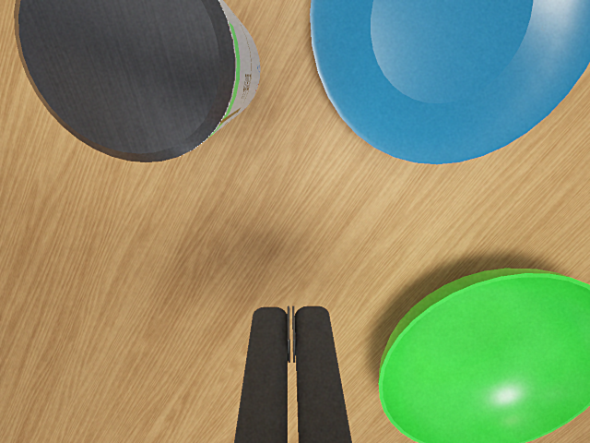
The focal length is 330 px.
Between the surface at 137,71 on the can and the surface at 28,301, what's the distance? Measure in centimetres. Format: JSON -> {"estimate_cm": 27.4}
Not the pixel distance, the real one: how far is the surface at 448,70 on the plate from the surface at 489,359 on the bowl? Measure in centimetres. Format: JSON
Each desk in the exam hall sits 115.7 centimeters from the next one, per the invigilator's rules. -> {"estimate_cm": 26.3}
